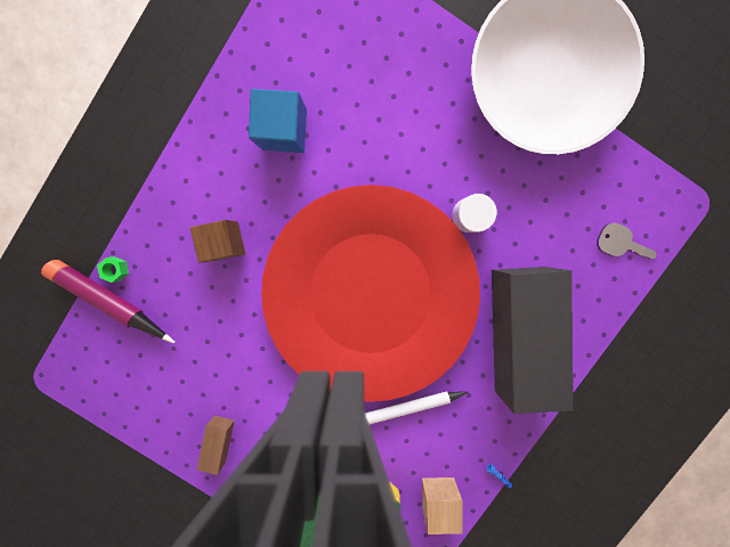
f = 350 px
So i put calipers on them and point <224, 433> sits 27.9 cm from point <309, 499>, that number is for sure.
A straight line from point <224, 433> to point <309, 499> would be 27.9 cm long.
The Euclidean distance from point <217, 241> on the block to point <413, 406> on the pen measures 21.9 cm.
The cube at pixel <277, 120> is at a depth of 26.4 cm.
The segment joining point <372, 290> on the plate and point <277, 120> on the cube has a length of 15.6 cm.
